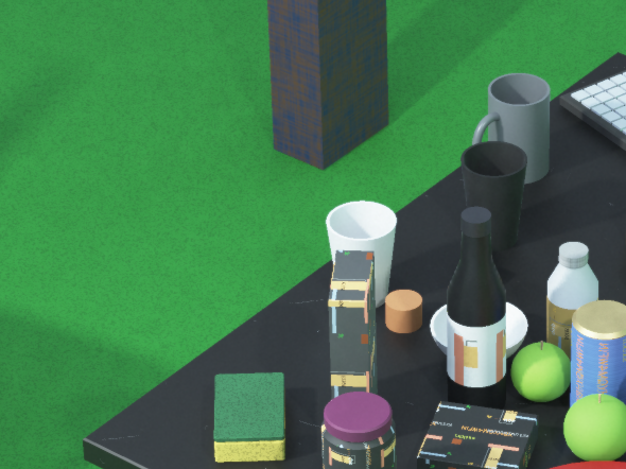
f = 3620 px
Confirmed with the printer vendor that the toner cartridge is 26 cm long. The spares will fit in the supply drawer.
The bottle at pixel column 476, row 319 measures 6 cm across.
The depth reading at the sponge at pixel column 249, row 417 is 365 cm.
